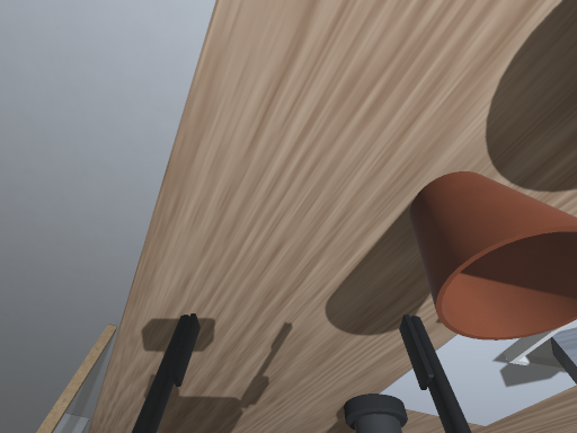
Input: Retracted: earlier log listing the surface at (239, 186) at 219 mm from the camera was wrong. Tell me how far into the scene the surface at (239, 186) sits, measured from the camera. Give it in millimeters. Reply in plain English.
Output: The scene depth at the surface at (239, 186) is 200 mm.
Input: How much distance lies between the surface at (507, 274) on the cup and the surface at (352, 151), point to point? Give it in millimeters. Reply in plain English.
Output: The distance from the surface at (507, 274) on the cup to the surface at (352, 151) is 132 mm.
